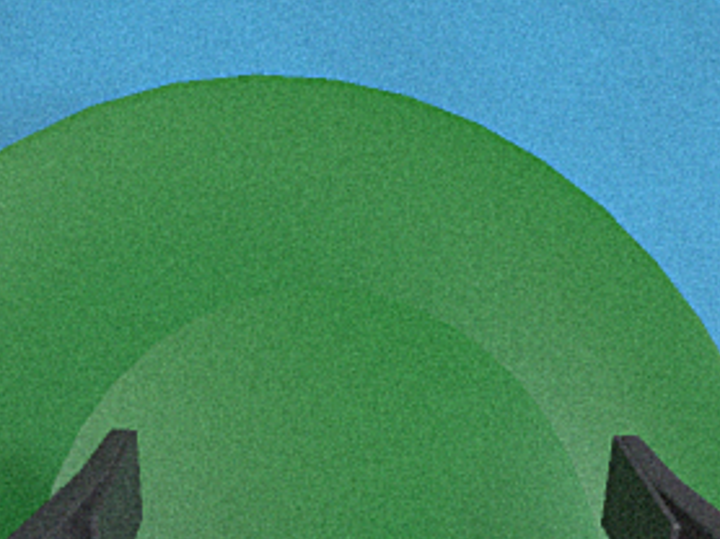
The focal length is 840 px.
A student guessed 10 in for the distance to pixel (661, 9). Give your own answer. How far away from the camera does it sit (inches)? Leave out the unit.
12.5
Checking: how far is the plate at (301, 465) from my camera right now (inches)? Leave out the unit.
7.9
